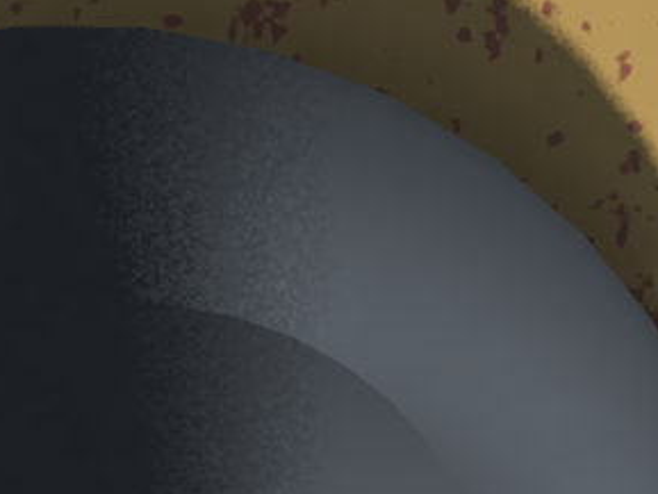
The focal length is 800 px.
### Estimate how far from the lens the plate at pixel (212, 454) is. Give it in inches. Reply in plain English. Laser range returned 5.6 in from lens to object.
Based on your figure, 5.6 in.

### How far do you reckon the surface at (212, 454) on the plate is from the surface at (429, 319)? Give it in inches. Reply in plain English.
1.8 in

